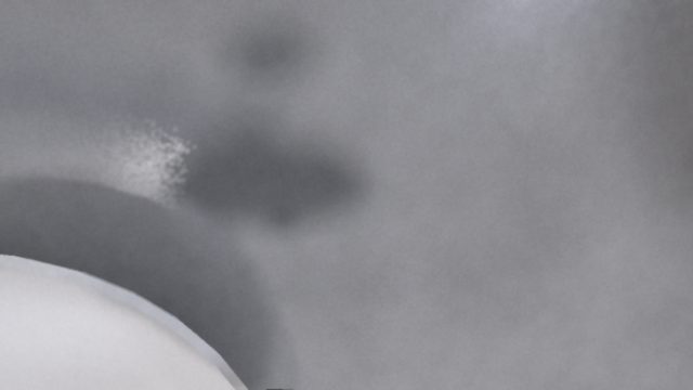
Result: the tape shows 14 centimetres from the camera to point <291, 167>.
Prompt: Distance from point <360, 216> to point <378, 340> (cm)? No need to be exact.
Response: Approximately 5 centimetres

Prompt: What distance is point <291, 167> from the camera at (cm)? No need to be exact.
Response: 14 centimetres

